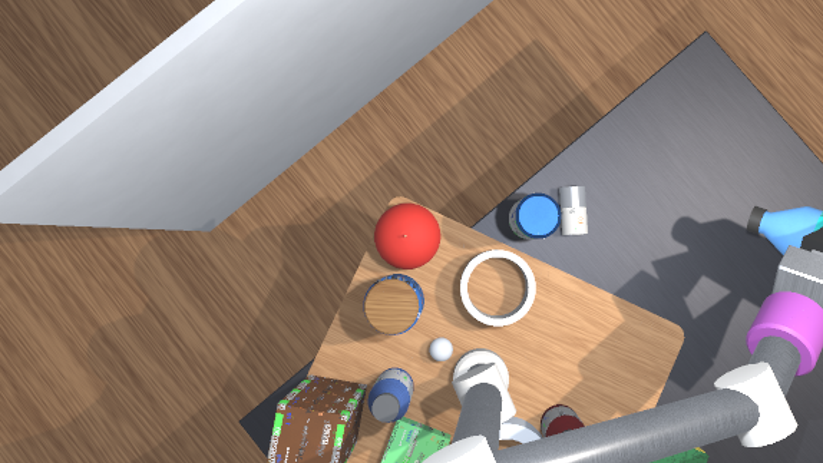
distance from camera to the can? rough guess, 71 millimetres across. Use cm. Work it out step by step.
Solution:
Actual size ≈ 5.7 cm
Edge pixels: (509, 216), (559, 216)
Size in pixels = 559 − 509 = 50 px
Focal length ≈ 850 px
Depth = focal length × actual size / size in pixels = 850 × 5.7 / 50 = 96.9 cm
